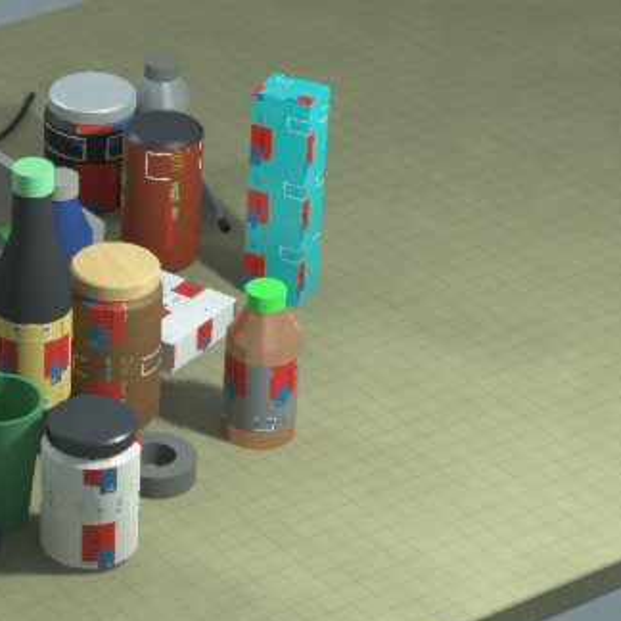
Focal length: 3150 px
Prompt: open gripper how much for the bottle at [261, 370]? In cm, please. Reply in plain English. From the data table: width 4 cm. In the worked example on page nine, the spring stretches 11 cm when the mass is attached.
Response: In reality, the bottle at [261, 370] is 4 cm wide.

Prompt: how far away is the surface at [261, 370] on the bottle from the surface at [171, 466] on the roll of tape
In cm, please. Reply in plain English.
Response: Going straight from the surface at [171, 466] on the roll of tape to the surface at [261, 370] on the bottle covers 7 cm.

